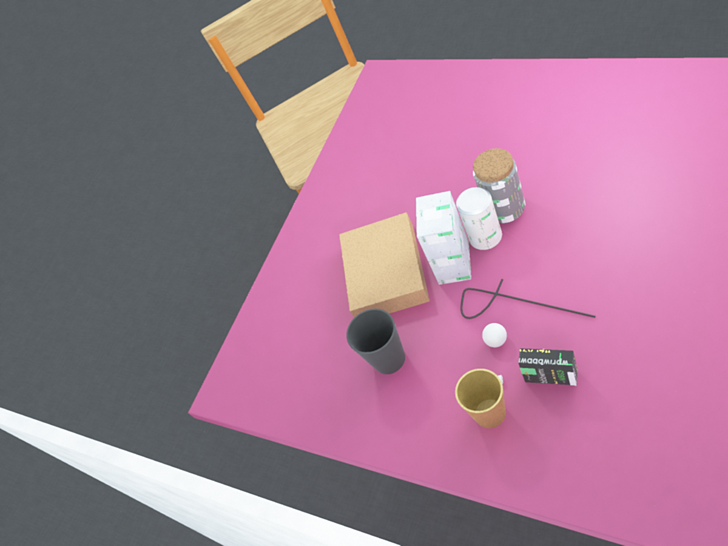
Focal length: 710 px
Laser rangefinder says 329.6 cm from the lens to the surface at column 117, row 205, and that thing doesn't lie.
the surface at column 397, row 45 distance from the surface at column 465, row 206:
214.1 cm
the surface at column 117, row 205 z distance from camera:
329.6 cm
